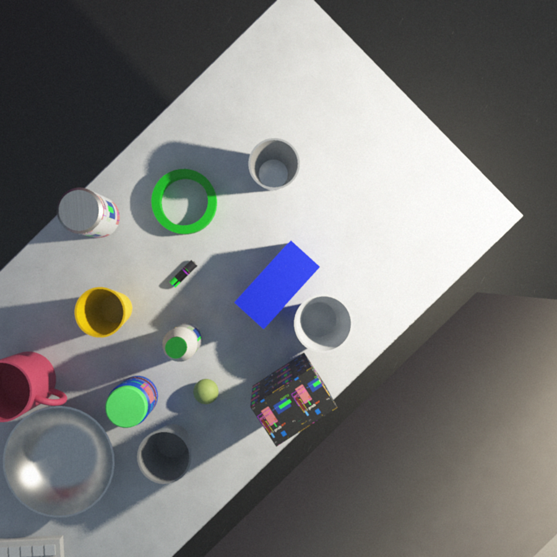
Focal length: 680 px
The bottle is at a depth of 953 mm.
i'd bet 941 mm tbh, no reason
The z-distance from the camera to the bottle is 953 mm.
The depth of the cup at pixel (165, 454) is 1087 mm.
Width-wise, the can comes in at 63 mm.
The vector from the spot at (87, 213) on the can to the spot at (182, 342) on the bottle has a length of 229 mm.
